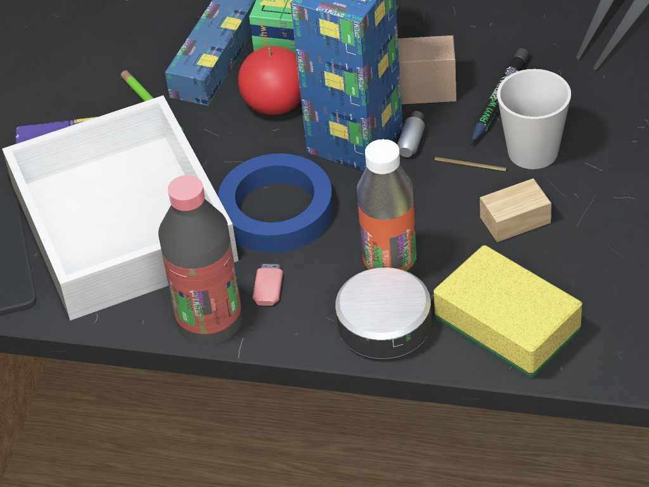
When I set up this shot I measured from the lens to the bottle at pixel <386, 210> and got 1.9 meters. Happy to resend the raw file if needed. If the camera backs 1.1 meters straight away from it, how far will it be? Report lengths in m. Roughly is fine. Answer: 3 meters
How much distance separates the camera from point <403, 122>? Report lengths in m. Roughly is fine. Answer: about 2.2 meters
